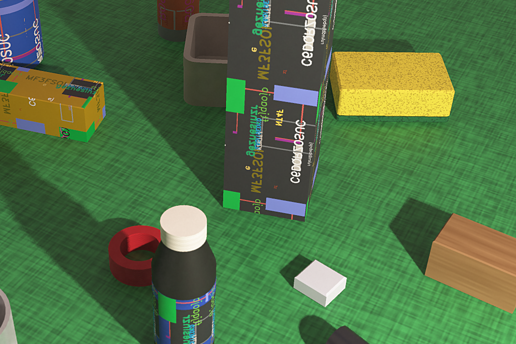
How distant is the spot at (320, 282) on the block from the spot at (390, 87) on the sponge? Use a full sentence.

The Euclidean distance from the spot at (390, 87) on the sponge to the spot at (320, 282) on the block measures 0.254 meters.

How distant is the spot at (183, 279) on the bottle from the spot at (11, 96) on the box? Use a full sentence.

The 3D distance between the spot at (11, 96) on the box and the spot at (183, 279) on the bottle comes to 0.337 meters.

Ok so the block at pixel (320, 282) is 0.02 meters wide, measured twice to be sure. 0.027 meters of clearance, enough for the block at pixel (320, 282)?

yep

